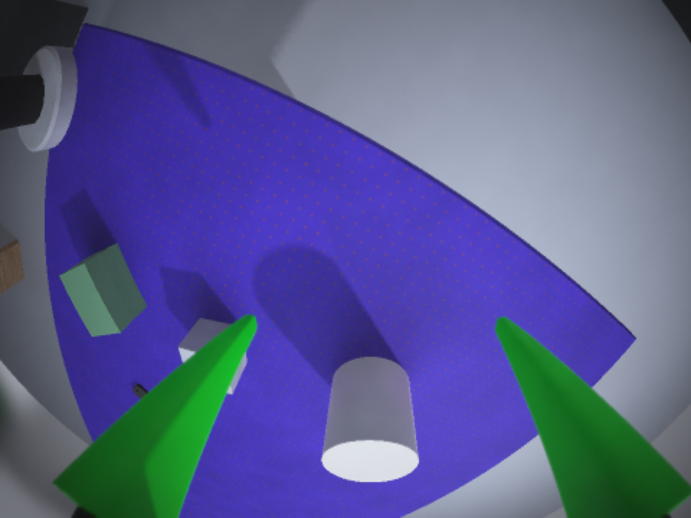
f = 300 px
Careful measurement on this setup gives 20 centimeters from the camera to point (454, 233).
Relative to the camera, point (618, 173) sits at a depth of 98.2 centimeters.
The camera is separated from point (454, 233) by 20 centimeters.
